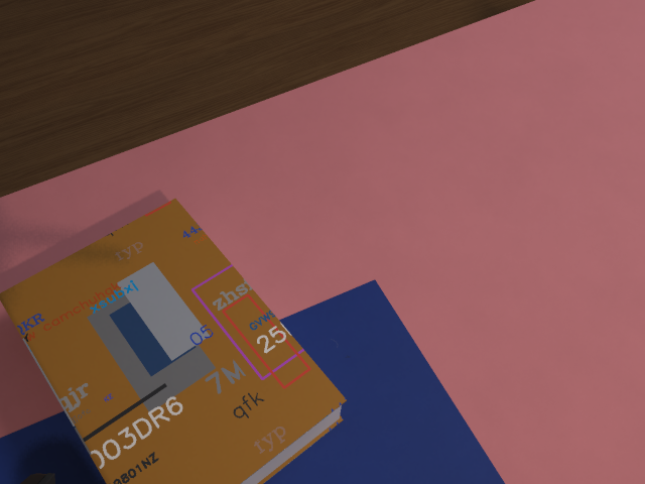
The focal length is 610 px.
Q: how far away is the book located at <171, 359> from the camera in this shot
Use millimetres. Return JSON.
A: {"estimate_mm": 347}
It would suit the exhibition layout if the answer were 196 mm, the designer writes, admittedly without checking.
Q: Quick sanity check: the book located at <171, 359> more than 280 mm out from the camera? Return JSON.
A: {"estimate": true}
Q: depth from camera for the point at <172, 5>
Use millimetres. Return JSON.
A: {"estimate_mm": 2088}
